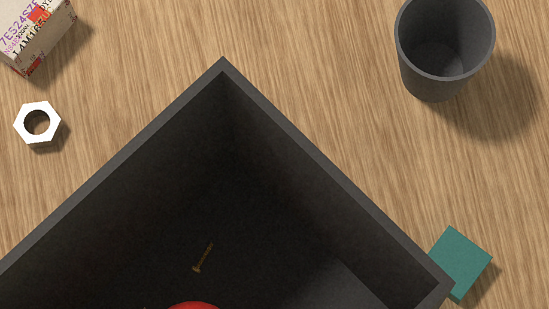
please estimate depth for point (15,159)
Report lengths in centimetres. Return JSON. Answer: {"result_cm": 102.7}
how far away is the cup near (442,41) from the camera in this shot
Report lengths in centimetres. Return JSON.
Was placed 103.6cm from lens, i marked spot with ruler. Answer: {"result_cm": 103.6}
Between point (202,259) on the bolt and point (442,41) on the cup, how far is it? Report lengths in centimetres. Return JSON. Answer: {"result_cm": 25.7}
